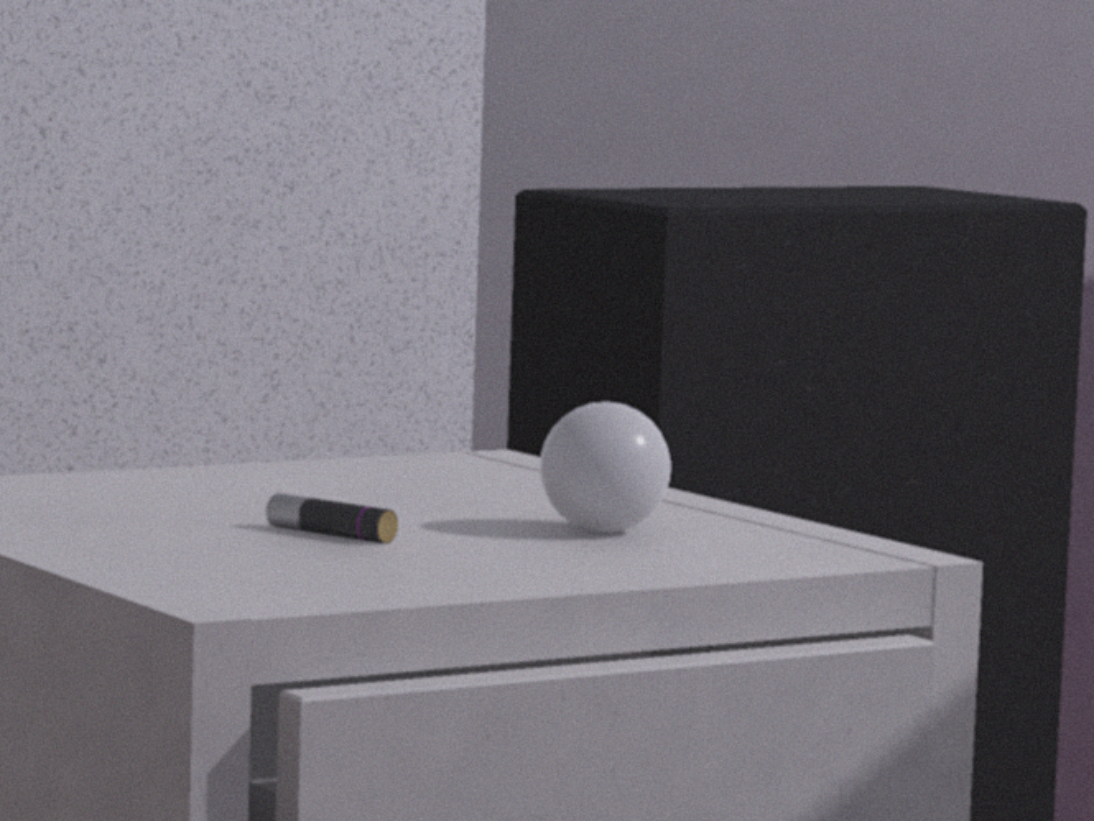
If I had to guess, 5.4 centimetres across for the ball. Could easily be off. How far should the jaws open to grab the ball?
about 3.9 centimetres
